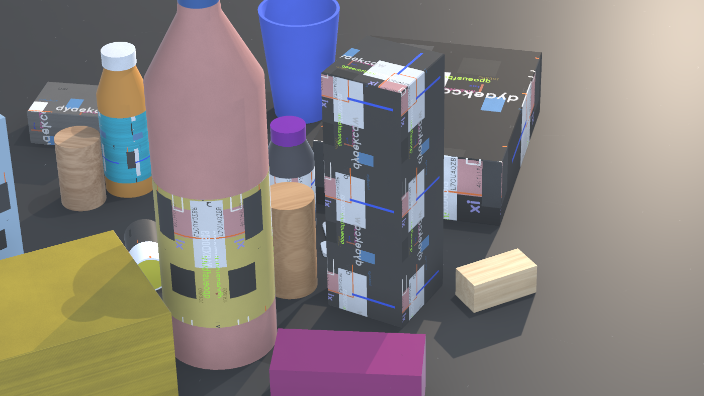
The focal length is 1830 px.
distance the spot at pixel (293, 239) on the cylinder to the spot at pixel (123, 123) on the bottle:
0.7 ft
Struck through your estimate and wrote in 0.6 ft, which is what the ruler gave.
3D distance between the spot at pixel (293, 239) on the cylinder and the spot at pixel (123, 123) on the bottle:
0.6 ft
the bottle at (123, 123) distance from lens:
4.3 ft
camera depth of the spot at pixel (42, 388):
3.5 ft
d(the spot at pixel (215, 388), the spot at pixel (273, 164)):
0.6 ft
